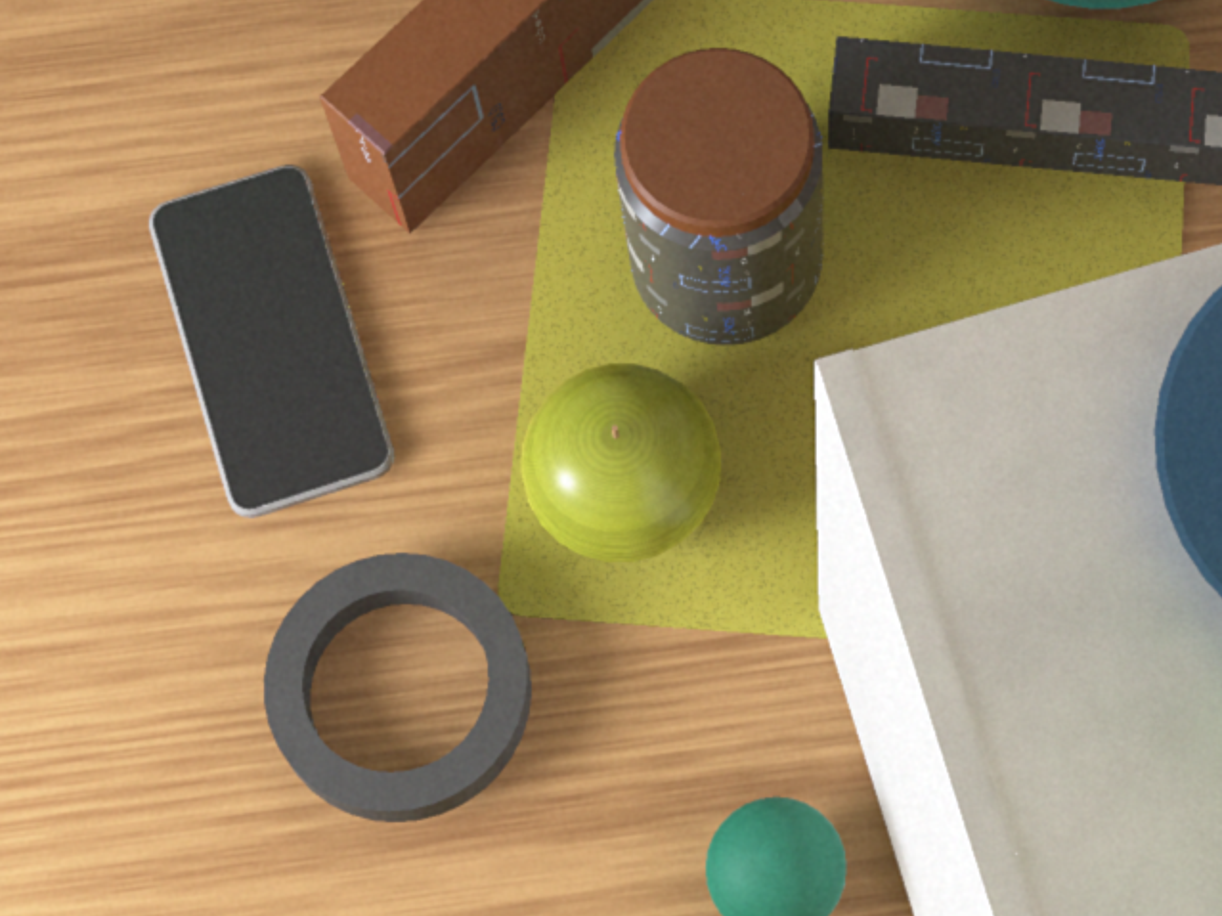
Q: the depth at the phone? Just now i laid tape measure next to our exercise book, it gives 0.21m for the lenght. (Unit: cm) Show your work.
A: Actual span ≈ 14.9 cm
Endpoints: (221, 184), (317, 496)
Span in the image = √((317 − 221)² + (496 − 184)²) = 326 px
Focal length ≈ 3450 px
Distance = focal length × actual span ÷ span in the image = 3450 × 14.9 ÷ 326 = 157.7 cm
